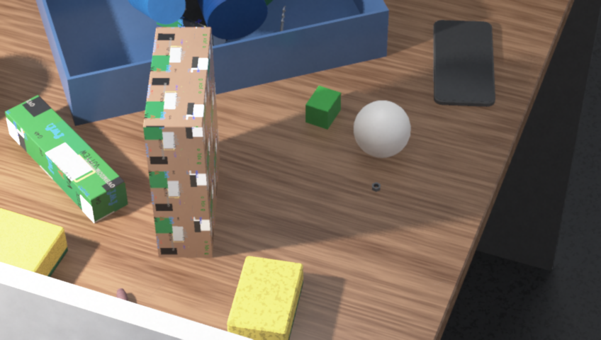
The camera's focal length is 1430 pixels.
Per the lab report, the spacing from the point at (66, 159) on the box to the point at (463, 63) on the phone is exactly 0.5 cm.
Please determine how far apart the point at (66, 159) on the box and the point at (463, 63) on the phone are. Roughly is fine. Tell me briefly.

About 0.5 m, going by the photo. Is 0.5 cm a typo?

